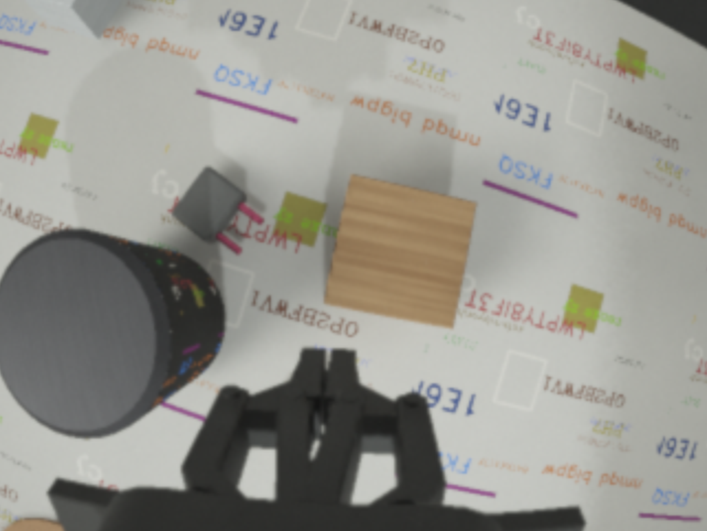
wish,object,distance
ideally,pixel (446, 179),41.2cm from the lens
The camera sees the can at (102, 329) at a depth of 16cm.
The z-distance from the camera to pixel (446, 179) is 28.1cm.
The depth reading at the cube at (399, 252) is 22cm.
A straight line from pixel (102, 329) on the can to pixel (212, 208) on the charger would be 10.9cm long.
